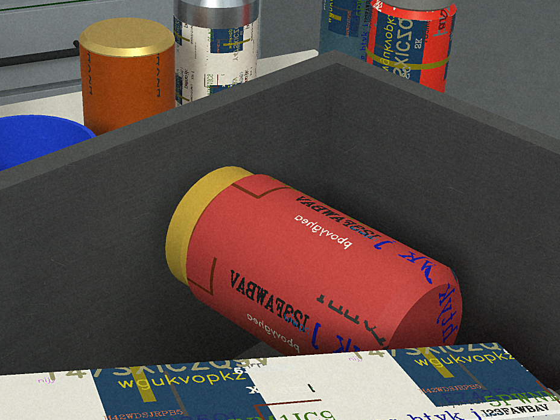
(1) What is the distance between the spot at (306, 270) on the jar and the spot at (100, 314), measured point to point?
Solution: Roughly 11.9 centimetres.
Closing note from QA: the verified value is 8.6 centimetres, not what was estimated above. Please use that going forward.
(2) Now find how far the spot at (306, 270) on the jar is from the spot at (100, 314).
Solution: 8.6 centimetres.
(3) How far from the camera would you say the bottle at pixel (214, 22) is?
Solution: Roughly 54.3 centimetres.
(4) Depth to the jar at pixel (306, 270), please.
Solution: Roughly 29.9 centimetres.
